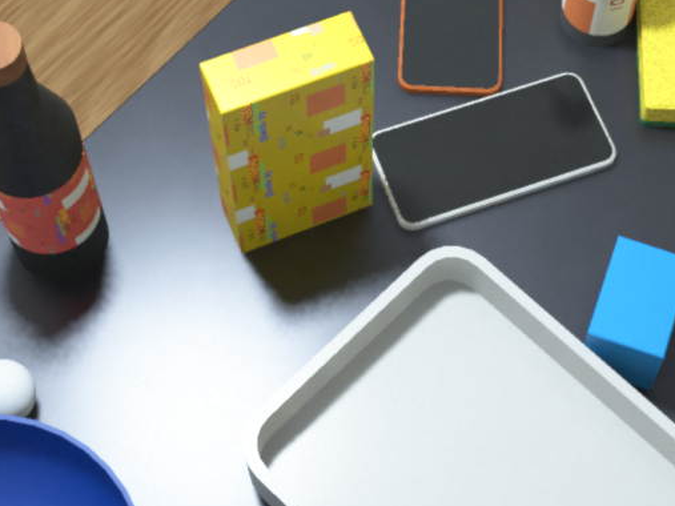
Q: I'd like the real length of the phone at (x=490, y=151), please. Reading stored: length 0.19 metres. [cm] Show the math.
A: Actual size: about 19.0 cm (as stated)
So the length is 19.0 cm.
